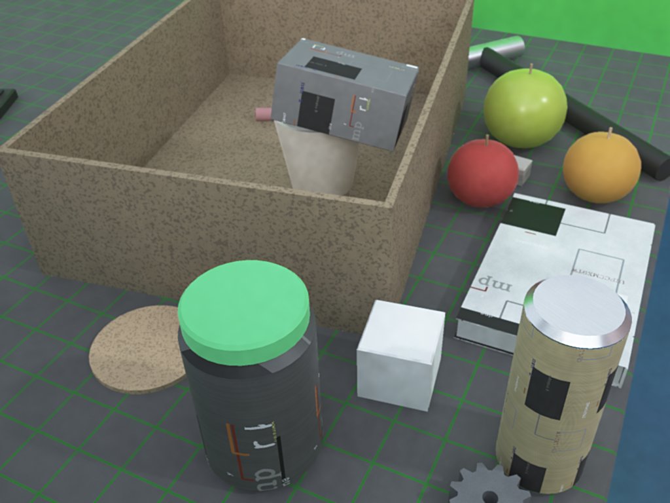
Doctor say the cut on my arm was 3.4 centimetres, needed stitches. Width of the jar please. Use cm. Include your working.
Distance from the camera ~ 38.7 cm
Opposite edges: (189, 390), (317, 359)
Size in pixels = sqrt((317 - 189)**2 + (390 - 359)**2) = 132 px
Focal length ~ 700 px
True size = distance from the camera * size in pixels / focal length = 38.7 * 132 / 700 = 7.3 cm
